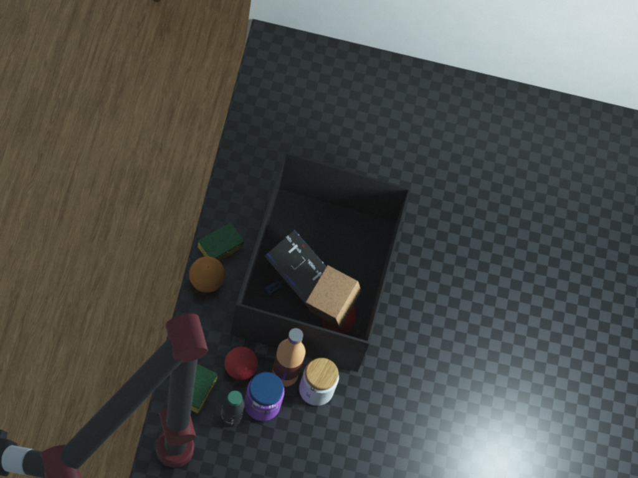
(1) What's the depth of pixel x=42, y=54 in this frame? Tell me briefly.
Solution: Its depth is about 15 feet.
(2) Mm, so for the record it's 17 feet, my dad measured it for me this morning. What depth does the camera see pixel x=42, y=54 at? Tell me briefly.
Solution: From what you told me, 17 feet.
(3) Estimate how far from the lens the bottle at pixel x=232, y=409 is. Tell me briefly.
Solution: Depth: 11.4 feet.
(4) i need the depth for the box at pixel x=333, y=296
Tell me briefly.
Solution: That's 11.6 feet.
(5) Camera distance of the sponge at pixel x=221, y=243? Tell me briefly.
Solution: 12.3 feet.
